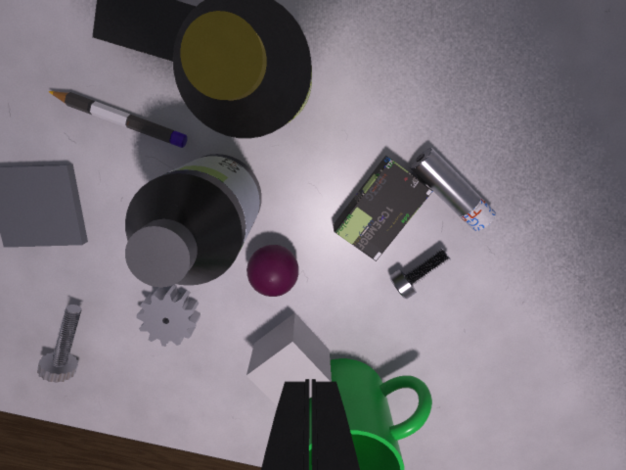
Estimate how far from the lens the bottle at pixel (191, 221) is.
21.3 cm
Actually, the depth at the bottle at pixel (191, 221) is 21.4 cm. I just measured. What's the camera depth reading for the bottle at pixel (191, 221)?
21.4 cm
